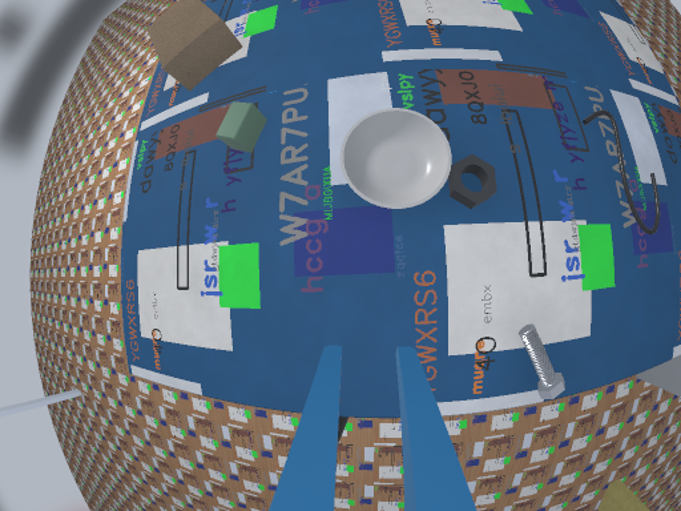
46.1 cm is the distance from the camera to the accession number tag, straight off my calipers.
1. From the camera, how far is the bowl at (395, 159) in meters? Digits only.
0.241
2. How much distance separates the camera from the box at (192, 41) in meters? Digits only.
0.244
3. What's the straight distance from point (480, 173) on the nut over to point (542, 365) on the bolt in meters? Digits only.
0.177
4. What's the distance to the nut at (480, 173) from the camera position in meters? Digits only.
0.218
